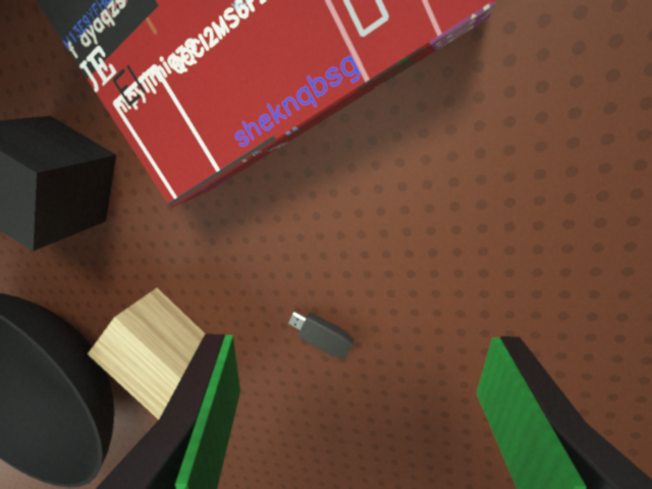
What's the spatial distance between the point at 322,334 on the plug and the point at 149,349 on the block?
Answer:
3.4 inches.
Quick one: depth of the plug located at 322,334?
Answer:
7.3 inches.
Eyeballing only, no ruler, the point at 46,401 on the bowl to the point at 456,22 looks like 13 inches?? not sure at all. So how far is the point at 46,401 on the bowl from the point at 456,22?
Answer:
14.1 inches.
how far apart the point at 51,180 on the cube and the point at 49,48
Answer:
2.6 inches.
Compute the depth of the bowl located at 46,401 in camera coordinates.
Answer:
11.4 inches.
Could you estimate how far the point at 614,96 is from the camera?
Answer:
4.8 inches.
